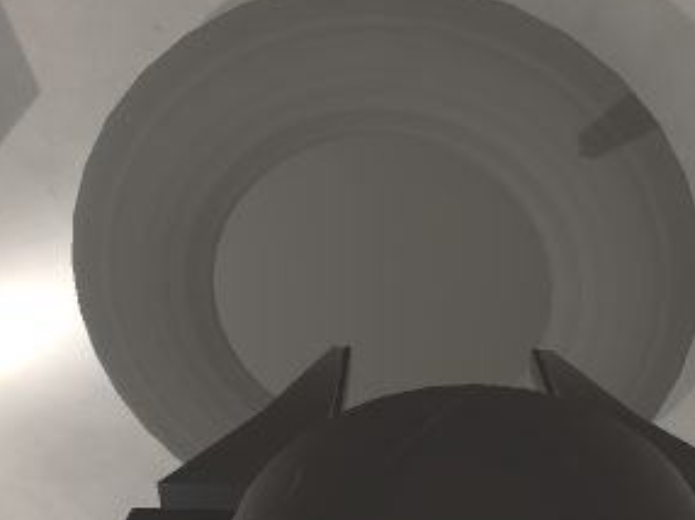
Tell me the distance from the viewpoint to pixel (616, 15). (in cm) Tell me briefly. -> Maybe 18.1 cm.
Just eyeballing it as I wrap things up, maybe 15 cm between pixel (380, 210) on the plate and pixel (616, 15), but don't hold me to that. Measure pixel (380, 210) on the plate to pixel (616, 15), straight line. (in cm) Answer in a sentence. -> I get 9.1 cm.
